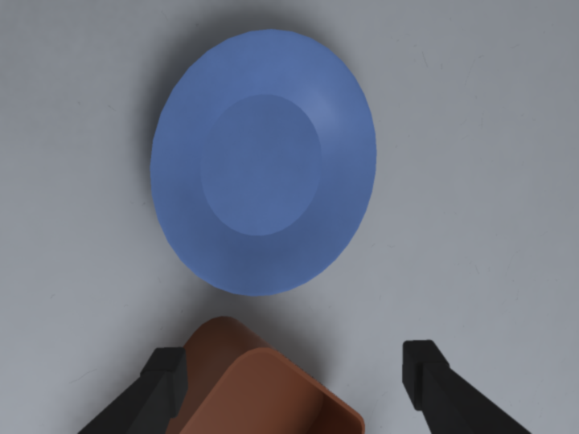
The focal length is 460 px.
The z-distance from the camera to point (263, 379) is 0.328 metres.
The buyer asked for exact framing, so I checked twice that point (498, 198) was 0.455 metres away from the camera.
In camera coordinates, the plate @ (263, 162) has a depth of 0.29 metres.
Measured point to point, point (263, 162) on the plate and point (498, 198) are 0.277 metres apart.
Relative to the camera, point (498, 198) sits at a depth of 0.455 metres.
